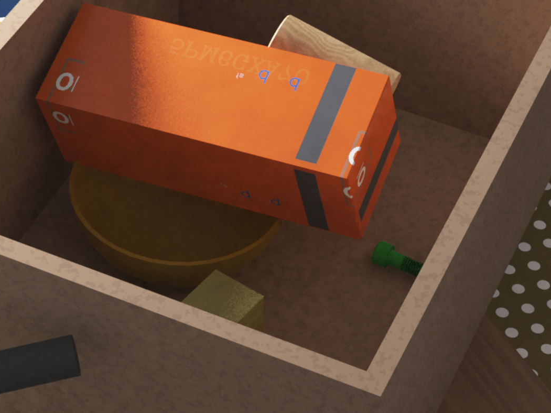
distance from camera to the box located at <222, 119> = 1082 millimetres
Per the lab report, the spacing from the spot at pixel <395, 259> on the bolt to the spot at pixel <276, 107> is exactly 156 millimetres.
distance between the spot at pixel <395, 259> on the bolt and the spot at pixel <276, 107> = 156 millimetres
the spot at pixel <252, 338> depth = 918 millimetres
